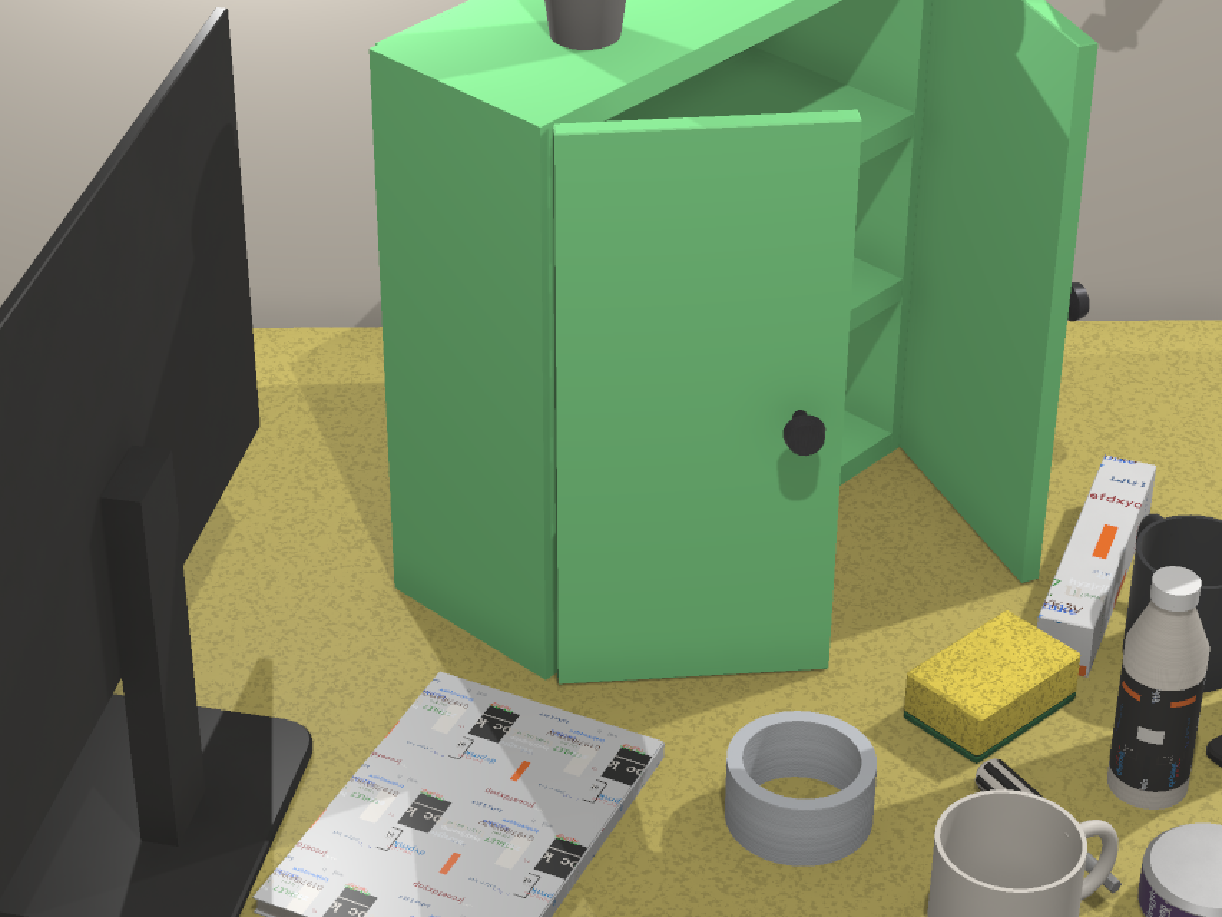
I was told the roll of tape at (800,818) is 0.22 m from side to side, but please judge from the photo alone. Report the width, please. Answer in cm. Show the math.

Distance ≈ 184.5 cm
Endpoints: (727, 785), (874, 791)
Apparent size = √((874 − 727)² + (791 − 785)²) = 147 px
Focal length ≈ 2920 px
Actual size = distance × apparent size / focal length = 184.5 × 147 / 2920 = 9.3 cm
